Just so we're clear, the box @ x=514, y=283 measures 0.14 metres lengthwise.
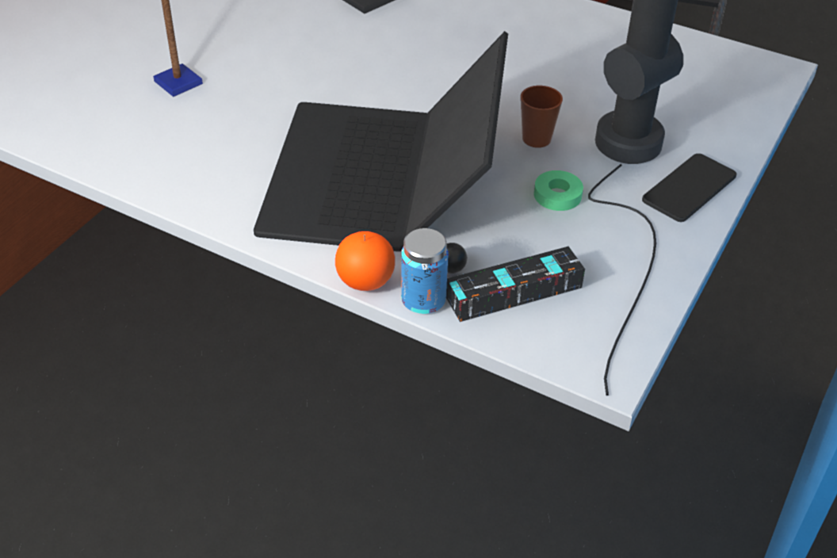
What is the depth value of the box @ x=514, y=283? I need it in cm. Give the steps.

Actual size ≈ 14.0 cm (from the question)
Opposite edges: (448, 301), (581, 264)
Size in pixels = √((581 − 448)² + (301 − 264)²) = 138 px
Focal length ≈ 1090 px
Distance from the camera = focal length × actual size ÷ size in pixels = 1090 × 14.0 ÷ 138 = 110.6 cm
